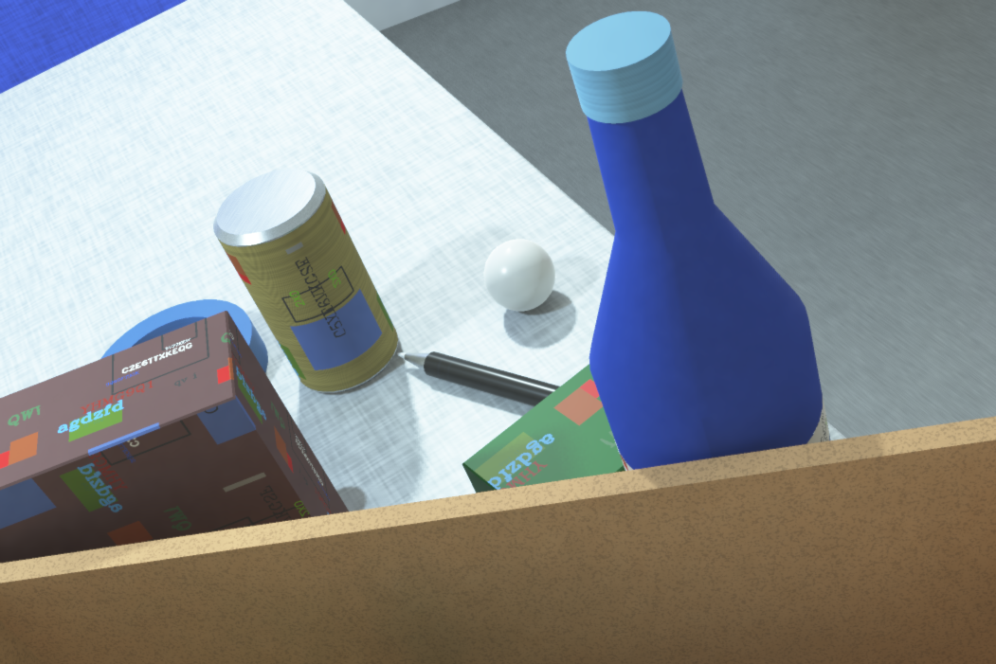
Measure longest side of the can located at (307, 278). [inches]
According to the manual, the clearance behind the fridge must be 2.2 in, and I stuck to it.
5.2 in
